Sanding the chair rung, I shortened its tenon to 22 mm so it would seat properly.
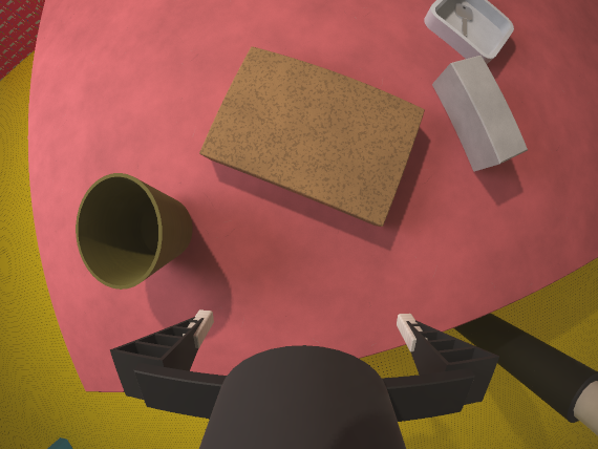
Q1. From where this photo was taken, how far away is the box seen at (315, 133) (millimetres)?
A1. The box seen at (315, 133) sits 250 mm from the camera.

